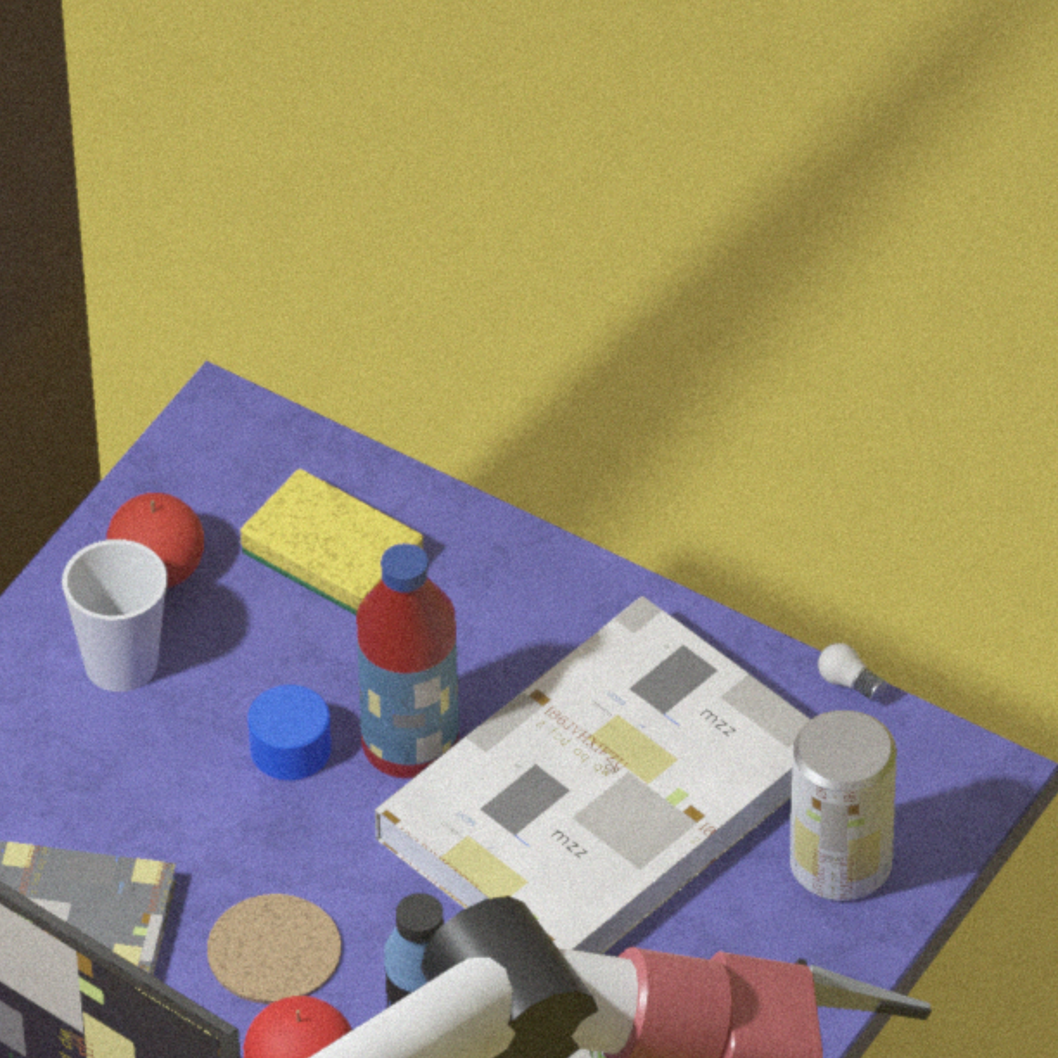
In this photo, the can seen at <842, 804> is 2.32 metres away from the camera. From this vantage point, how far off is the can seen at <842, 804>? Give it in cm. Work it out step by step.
Distance from the camera = 232.0 cm (from the question)
There's nothing to calculate: the depth is 232.0 cm.
